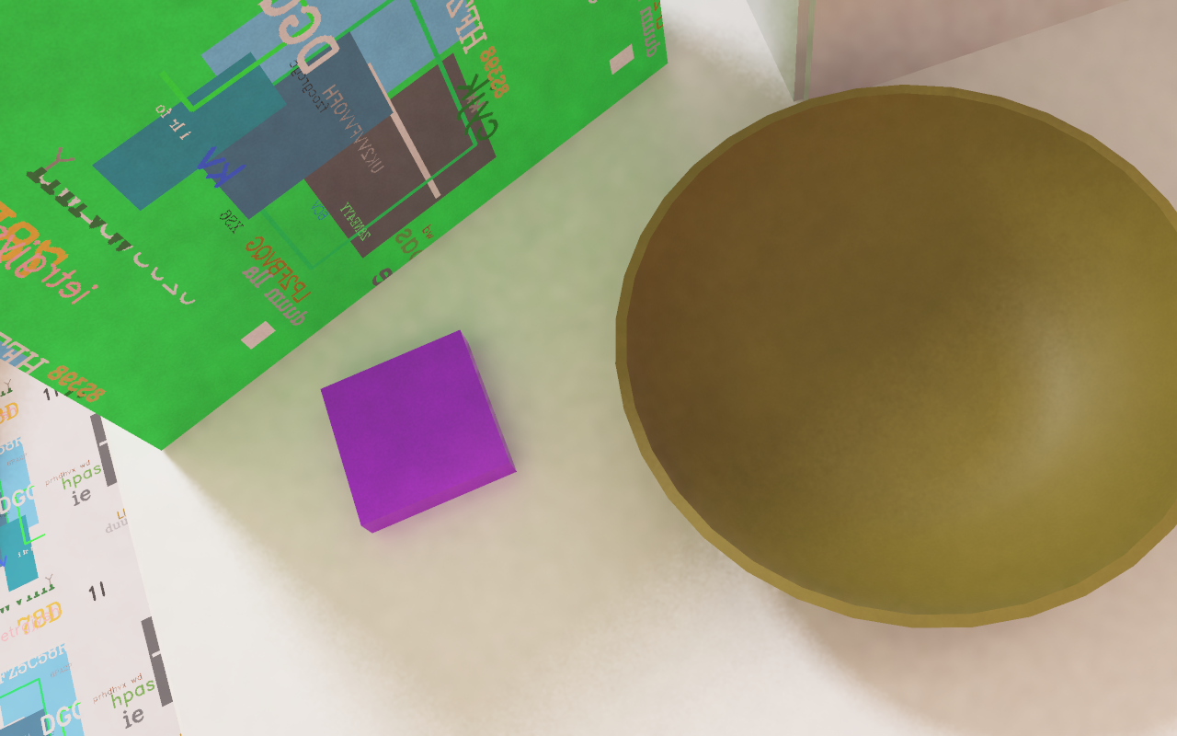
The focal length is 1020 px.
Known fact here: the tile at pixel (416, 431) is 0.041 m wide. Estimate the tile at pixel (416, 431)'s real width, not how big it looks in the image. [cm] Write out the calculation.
True span ≈ 4.1 cm (from the question)
Answer: 4.1 cm
